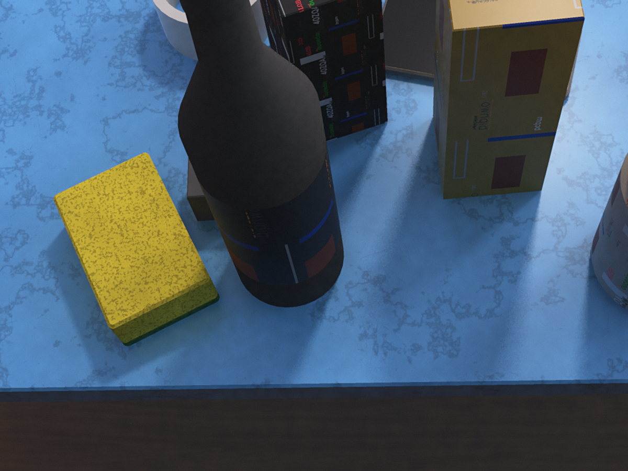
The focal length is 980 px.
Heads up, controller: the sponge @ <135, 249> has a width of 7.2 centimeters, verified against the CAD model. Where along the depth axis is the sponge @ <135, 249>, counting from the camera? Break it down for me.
Physical size ≈ 7.2 cm, as given
Endpoints: (85, 273), (183, 224)
Size in the image = √((183 − 85)² + (273 − 224)²) = 110 px
Depth = focal length × physical size / size in the image = 980 × 7.2 / 110 = 64.1 cm
